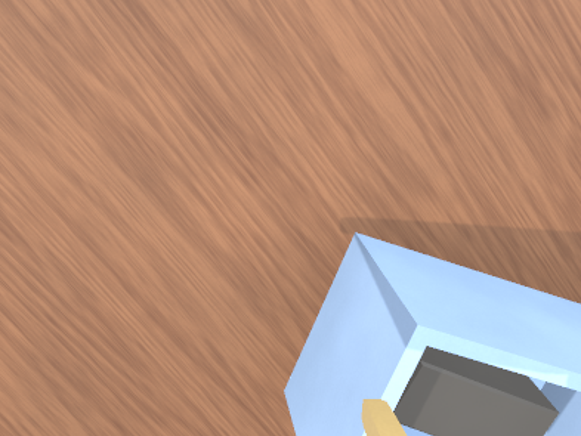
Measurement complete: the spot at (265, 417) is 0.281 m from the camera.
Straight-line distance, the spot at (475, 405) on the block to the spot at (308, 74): 0.121 m.
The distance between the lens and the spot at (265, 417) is 0.281 m.
